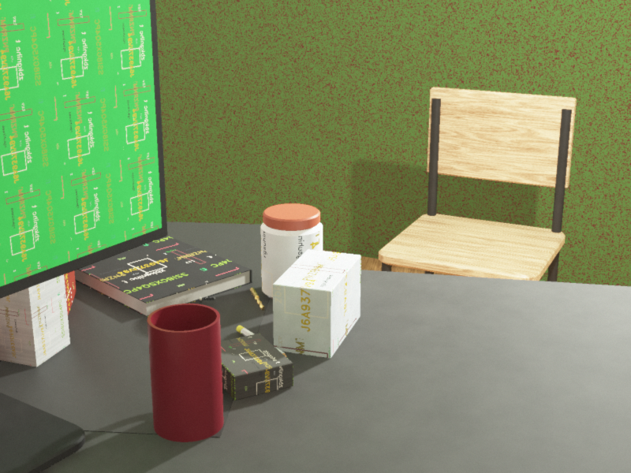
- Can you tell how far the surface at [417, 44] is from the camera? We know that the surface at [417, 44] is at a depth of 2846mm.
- 2846mm
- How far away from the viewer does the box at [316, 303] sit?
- 838mm
